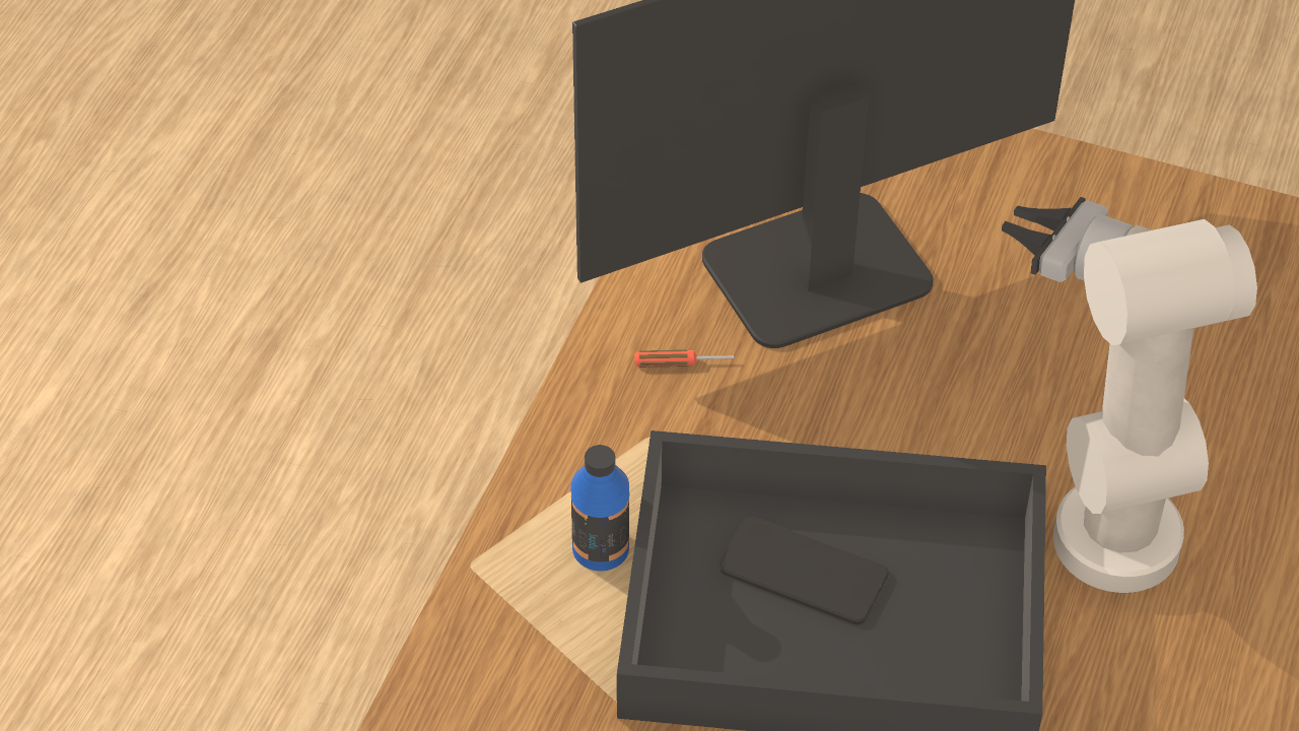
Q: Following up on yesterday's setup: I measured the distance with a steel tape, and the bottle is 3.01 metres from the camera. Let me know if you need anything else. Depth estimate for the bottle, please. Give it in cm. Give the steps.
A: Distance = 301.0 cm (your figure)
There's nothing to calculate: the depth is 301.0 cm.
